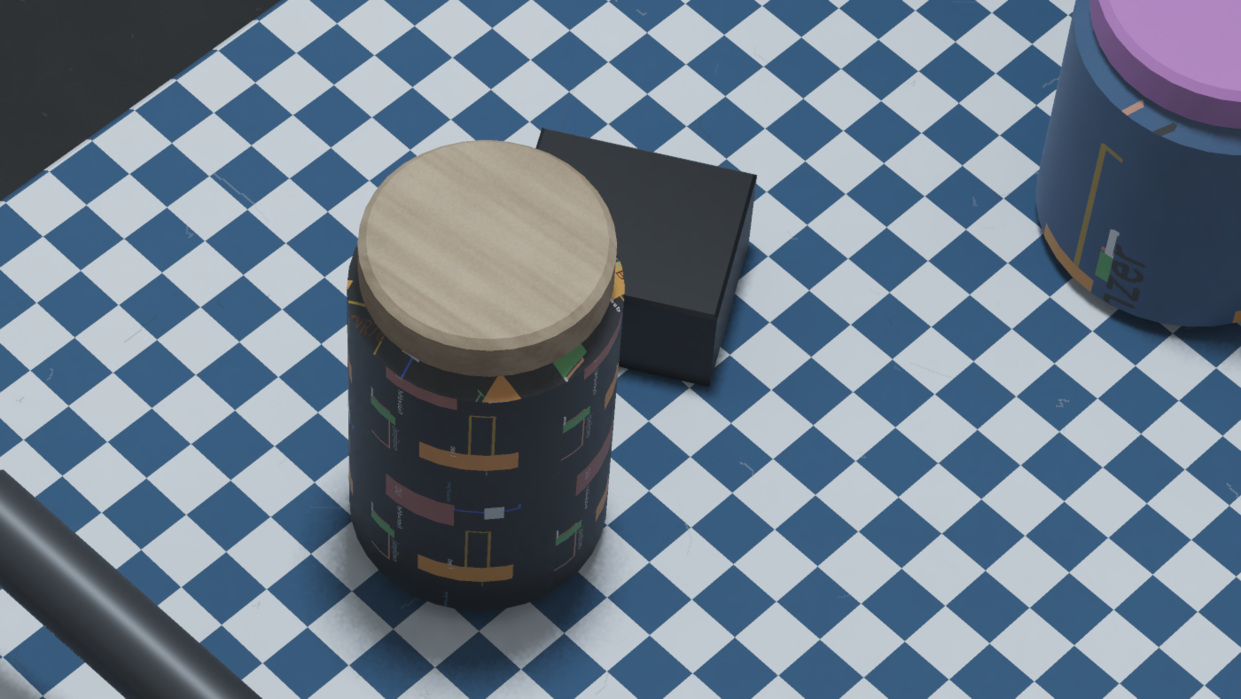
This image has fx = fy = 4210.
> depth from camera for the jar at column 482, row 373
Roughly 1004 mm.
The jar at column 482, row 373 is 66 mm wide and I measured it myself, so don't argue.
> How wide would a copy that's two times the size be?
132 mm.
